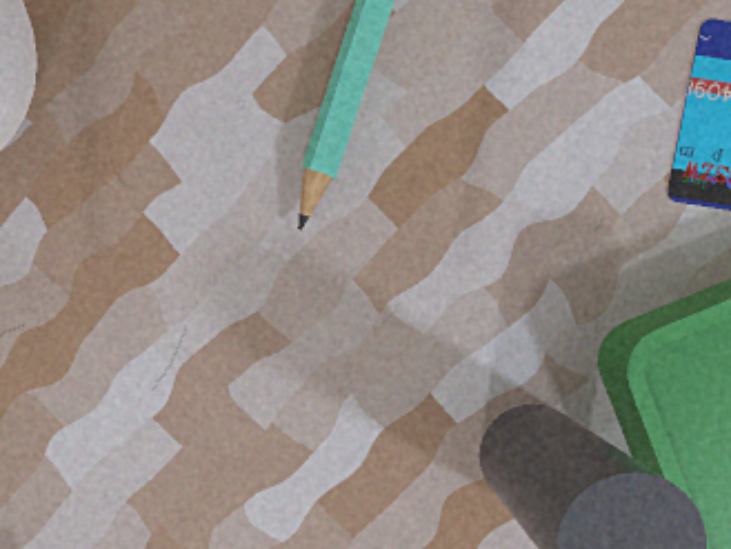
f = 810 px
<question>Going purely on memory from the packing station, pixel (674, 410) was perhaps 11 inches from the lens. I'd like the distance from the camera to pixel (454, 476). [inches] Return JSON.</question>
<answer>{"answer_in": 10}</answer>
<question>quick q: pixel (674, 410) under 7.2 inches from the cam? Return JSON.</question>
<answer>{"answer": false}</answer>
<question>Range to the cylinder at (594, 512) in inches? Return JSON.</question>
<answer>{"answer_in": 7}</answer>
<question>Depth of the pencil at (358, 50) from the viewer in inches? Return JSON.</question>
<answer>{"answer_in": 9.3}</answer>
